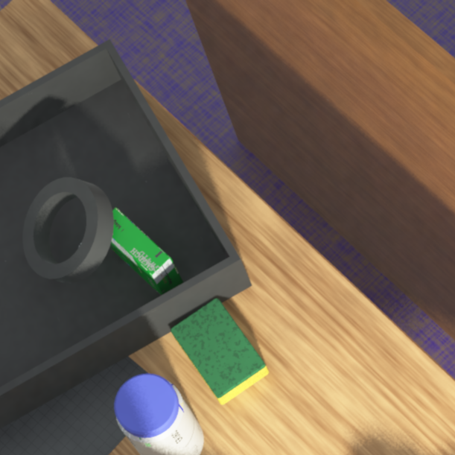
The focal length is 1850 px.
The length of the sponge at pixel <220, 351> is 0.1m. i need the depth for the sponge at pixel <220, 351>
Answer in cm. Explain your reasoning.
Actual size ~ 10.0 cm (as stated)
Opposite edges: (193, 313), (246, 388)
Size in pixels = sqrt((246 - 193)**2 + (388 - 313)**2) = 92 px
Depth = focal length * actual size / size in pixels = 1850 * 10.0 / 92 = 201.1 cm
